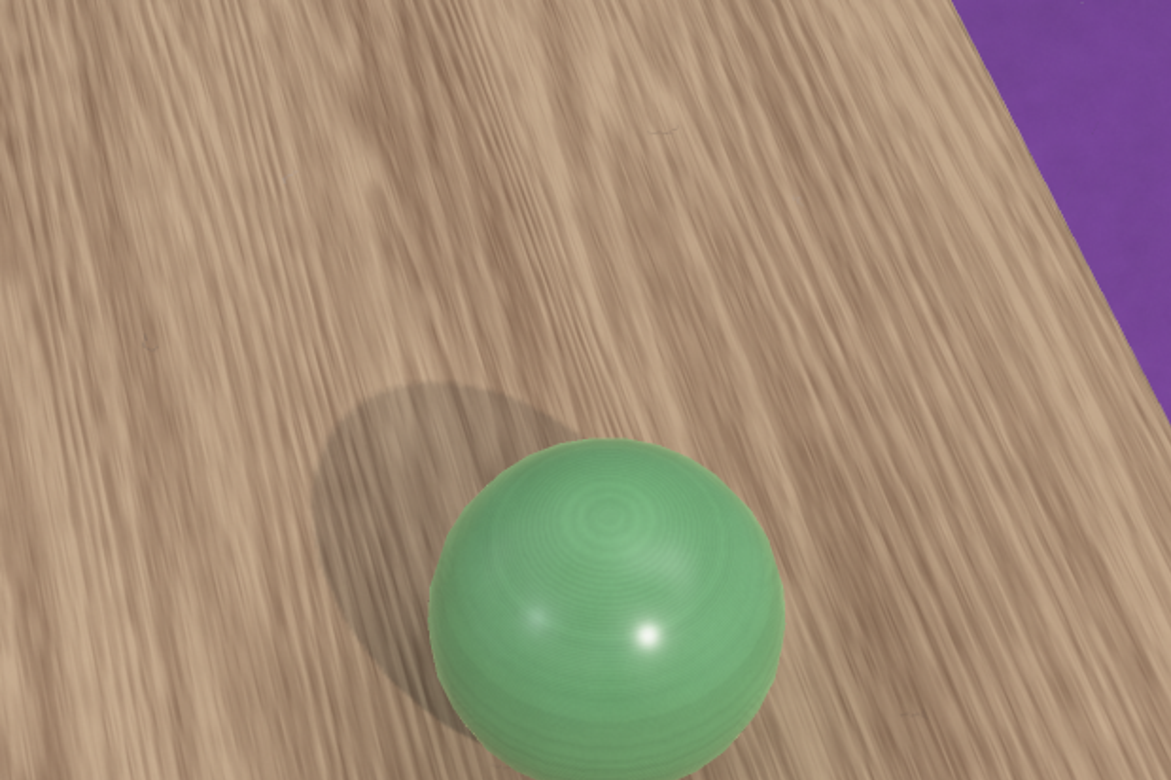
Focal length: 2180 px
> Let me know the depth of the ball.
32 centimeters.
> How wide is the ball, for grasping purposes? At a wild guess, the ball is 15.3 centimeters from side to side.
5.5 centimeters.
